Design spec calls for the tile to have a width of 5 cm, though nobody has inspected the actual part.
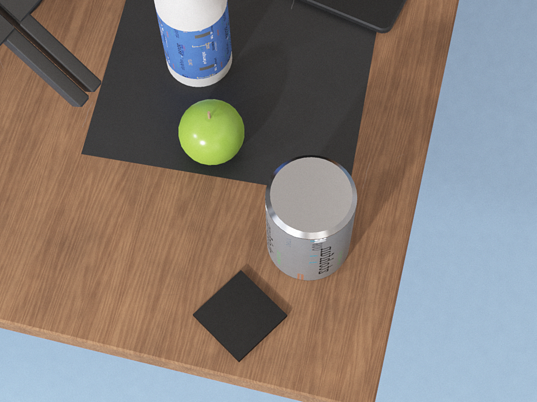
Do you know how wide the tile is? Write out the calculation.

Distance from the camera ≈ 88.6 cm
Edges: (216, 338), (263, 292)
Apparent size = √((263 − 216)² + (338 − 292)²) = 66 px
Focal length ≈ 1020 px
Real size = distance from the camera × apparent size ÷ focal length = 88.6 × 66 ÷ 1020 = 5.7 cm
